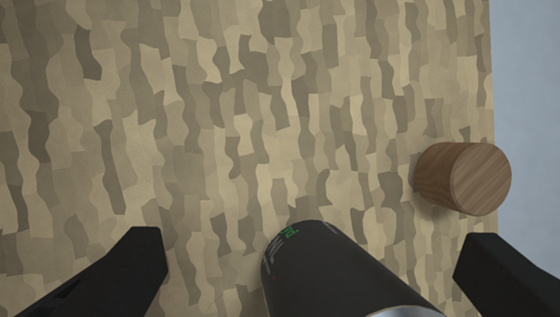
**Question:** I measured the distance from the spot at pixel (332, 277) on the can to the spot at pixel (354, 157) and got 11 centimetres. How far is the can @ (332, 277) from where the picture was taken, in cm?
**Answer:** 11.9cm

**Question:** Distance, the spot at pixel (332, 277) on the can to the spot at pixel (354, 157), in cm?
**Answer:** 11cm

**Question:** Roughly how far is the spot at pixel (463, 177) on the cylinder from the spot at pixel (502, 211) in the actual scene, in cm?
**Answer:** 126.1cm

